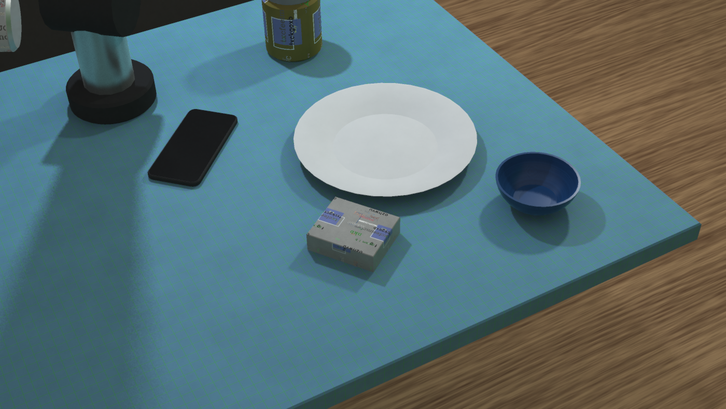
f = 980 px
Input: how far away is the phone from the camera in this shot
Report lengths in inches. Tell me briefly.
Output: 52.2 inches from the camera.
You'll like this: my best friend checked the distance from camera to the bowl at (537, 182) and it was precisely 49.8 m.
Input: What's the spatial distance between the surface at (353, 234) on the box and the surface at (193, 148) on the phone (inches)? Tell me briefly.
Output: About 11.5 inches.
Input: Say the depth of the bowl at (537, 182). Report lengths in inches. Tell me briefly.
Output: It looks closer to 49.8 inches, so I'd double-check that 49.8 m.
